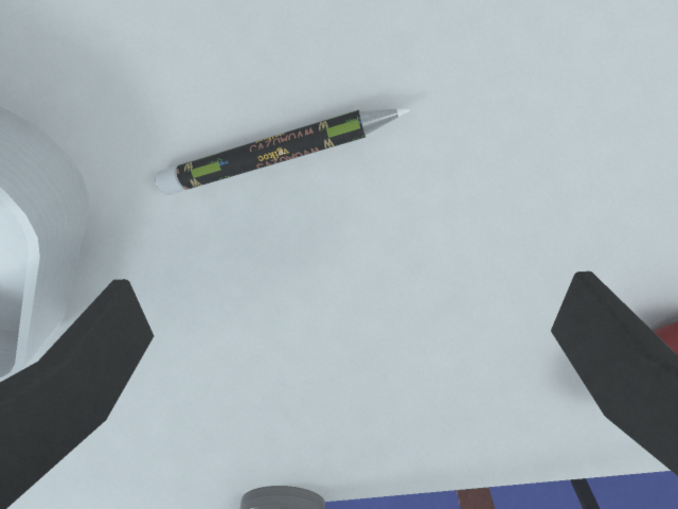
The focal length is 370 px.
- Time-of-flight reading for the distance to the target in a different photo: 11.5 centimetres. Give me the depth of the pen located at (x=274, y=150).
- 14.7 centimetres
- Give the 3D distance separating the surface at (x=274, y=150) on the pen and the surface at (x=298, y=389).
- 18.4 centimetres
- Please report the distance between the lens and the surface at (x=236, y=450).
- 32.4 centimetres
